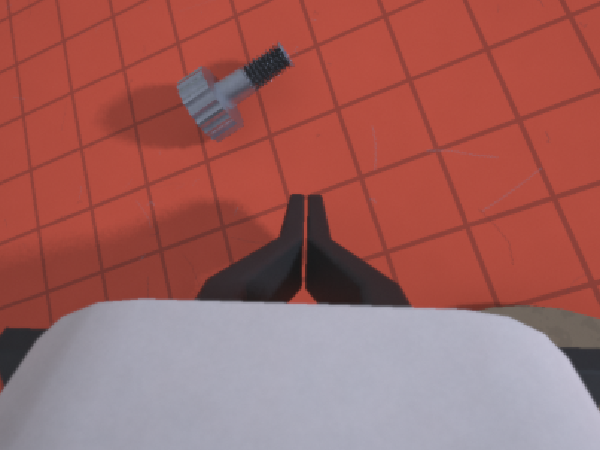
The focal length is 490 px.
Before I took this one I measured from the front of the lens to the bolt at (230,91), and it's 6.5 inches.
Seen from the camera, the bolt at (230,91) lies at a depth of 6.5 inches.
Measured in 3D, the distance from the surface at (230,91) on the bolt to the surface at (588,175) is 4.6 inches.
